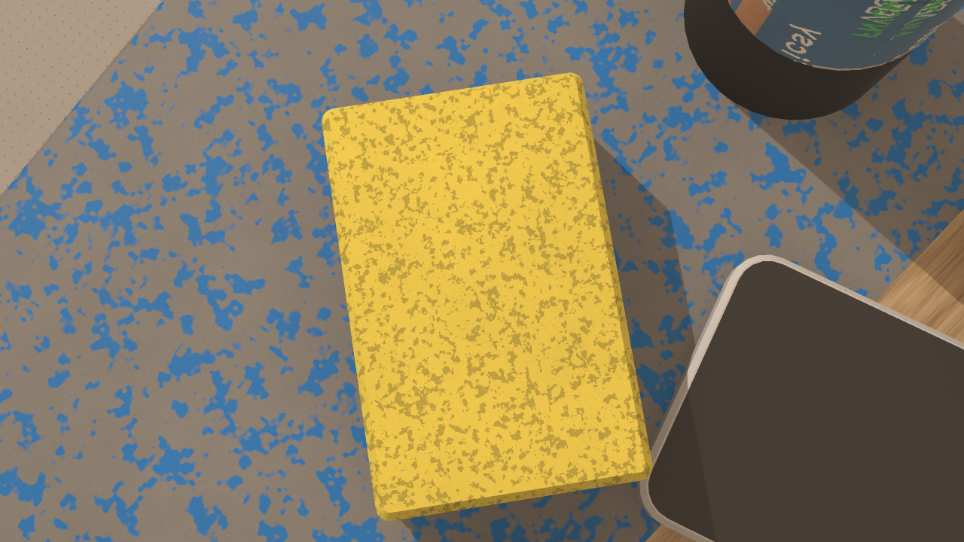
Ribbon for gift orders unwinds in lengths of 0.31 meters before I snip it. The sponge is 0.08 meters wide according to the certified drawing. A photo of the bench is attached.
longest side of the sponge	0.12 meters
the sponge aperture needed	0.08 meters
